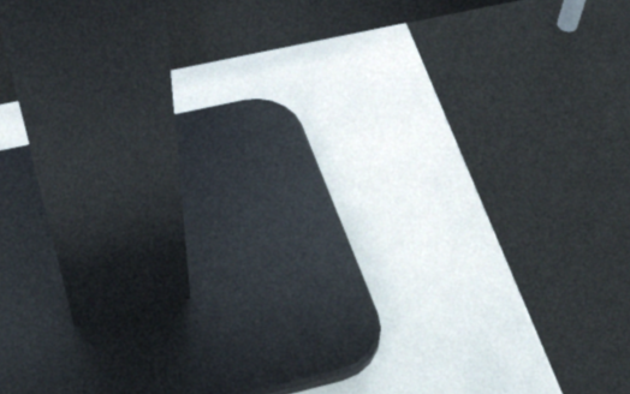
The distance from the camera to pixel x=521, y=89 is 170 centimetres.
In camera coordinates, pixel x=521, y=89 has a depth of 170 centimetres.
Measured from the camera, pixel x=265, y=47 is 49 centimetres away.
